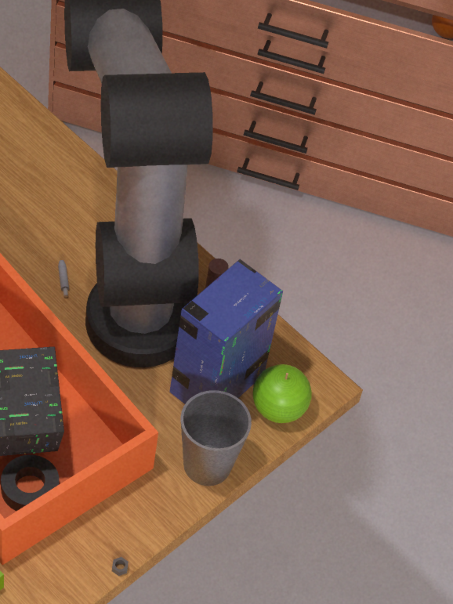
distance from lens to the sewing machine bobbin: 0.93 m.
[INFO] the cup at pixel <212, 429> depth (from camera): 1.8 m
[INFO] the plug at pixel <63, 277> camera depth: 1.93 m
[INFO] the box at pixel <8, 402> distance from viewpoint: 1.71 m
